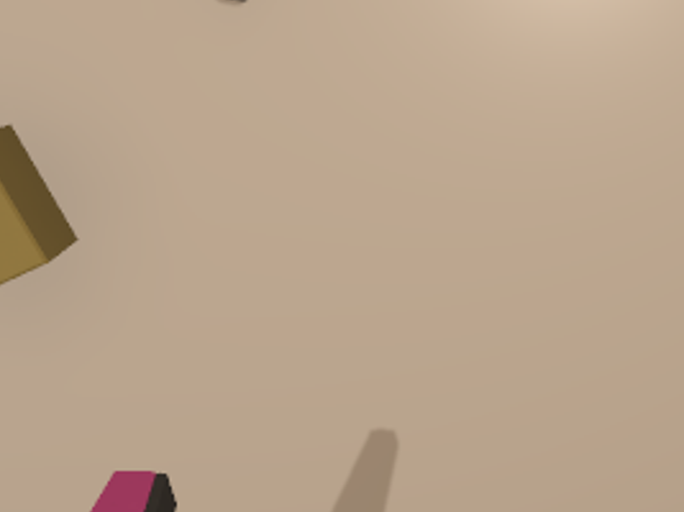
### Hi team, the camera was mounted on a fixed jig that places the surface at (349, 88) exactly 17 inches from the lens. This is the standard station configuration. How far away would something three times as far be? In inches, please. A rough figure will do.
51 inches

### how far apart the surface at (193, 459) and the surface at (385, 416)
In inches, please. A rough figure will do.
3 inches

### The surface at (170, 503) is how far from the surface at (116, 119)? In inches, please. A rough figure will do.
12 inches

